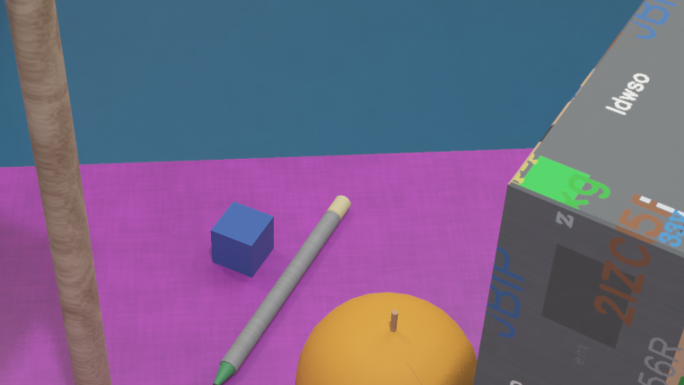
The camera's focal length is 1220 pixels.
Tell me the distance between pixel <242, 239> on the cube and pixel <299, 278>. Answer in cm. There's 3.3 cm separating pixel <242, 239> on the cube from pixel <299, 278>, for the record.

3.3 cm, going by the figure you gave.

